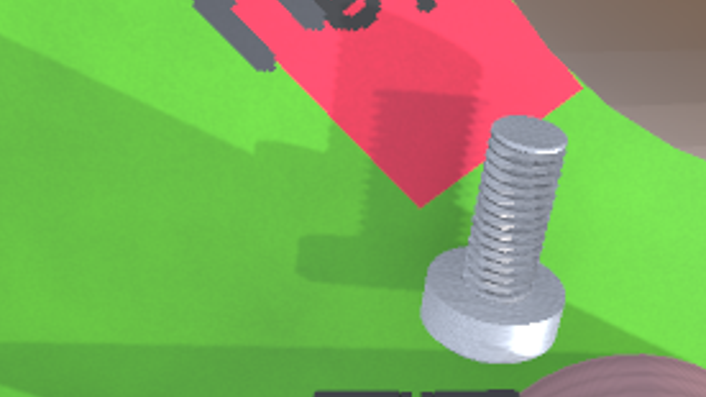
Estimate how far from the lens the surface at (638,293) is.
~183 millimeters

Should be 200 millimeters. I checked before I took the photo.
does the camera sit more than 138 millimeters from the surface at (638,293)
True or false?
True

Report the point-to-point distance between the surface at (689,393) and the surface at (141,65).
~116 millimeters

